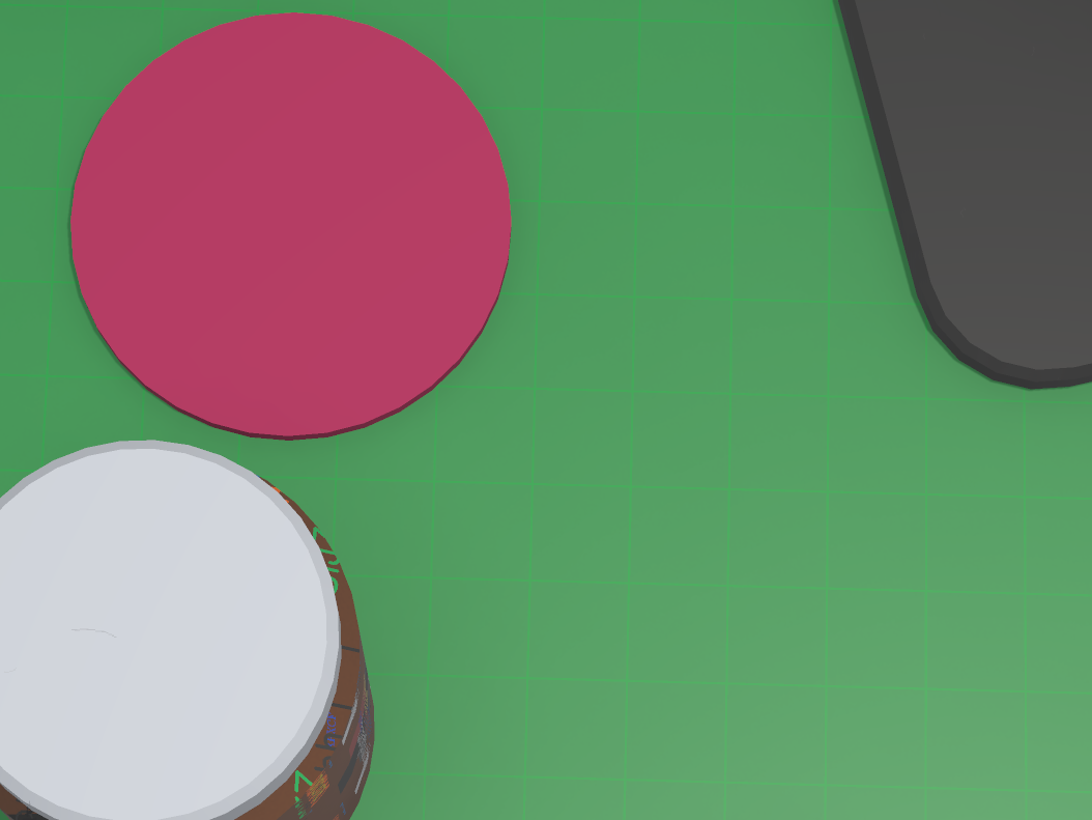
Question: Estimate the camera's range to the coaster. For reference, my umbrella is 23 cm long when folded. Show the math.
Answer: Actual size ≈ 9.0 cm
Endpoints: (72, 244), (510, 208)
Size in pixels = √((510 − 72)² + (244 − 208)²) = 439 px
Focal length ≈ 3780 px
Distance = focal length × actual size / size in pixels = 3780 × 9.0 / 439 = 77.5 cm
